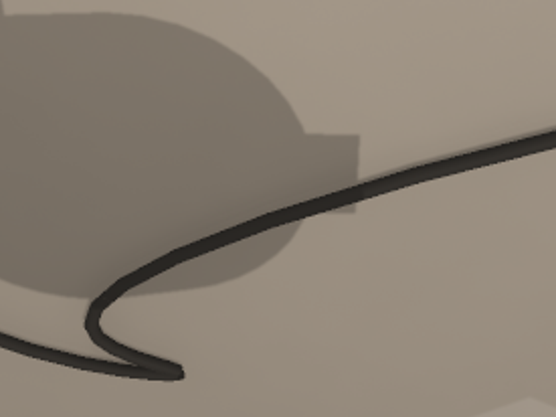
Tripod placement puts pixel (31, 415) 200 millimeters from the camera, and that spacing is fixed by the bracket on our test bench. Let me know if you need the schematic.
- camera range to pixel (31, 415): 200 millimeters.
